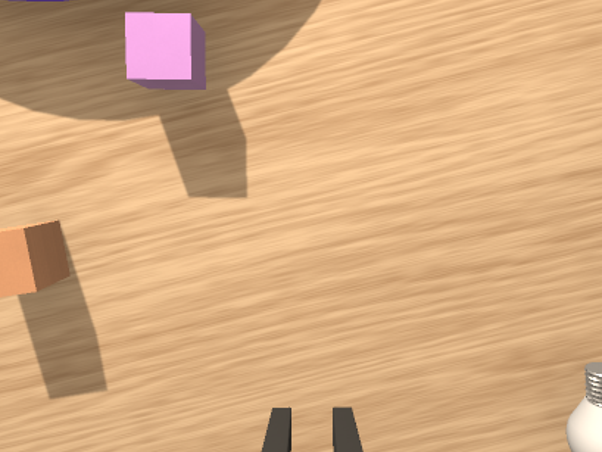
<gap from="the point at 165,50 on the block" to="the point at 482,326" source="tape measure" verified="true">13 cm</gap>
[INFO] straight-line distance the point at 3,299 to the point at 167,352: 6 cm
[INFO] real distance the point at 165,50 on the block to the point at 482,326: 13 cm
